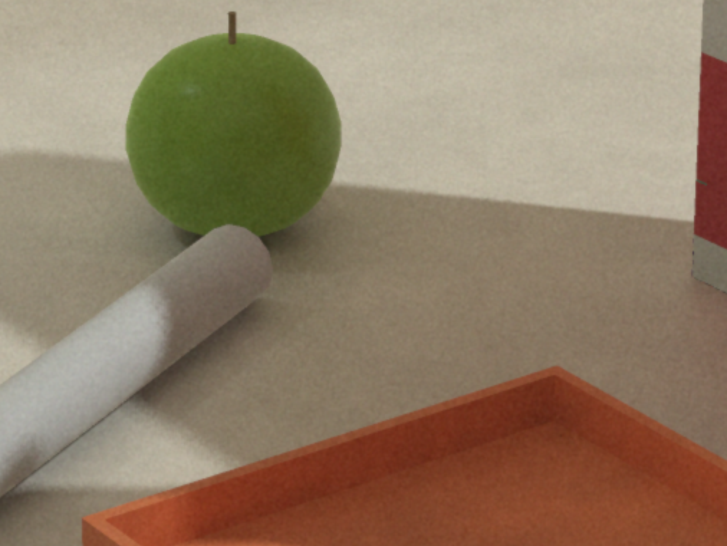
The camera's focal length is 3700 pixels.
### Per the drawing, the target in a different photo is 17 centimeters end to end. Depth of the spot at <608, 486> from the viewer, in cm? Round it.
Depth: 102 centimeters.

